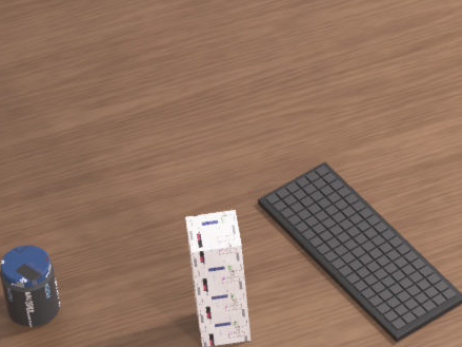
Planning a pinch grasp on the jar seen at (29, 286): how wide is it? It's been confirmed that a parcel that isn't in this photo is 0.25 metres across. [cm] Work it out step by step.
Distance from the camera ≈ 387.0 cm
Edges: (3, 291), (55, 281)
Apparent size = √((55 - 3)² + (291 - 281)²) = 53 px
Focal length ≈ 2610 px
True size = distance from the camera × apparent size / focal length = 387.0 × 53 / 2610 = 7.9 cm
